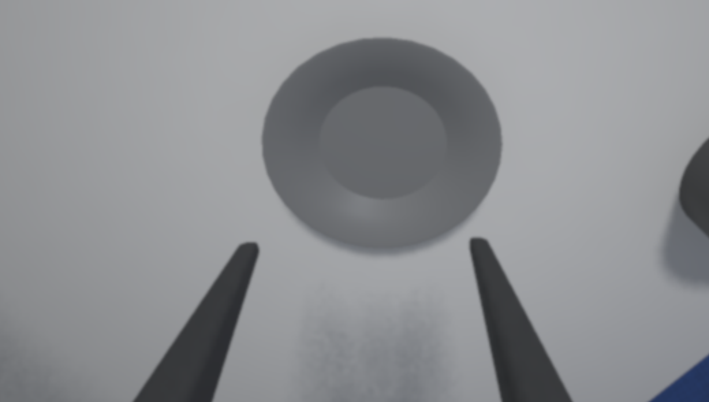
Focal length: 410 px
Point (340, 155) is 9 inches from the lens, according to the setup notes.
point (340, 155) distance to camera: 9 inches
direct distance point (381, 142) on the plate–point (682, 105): 6.5 inches
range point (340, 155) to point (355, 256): 3.1 inches
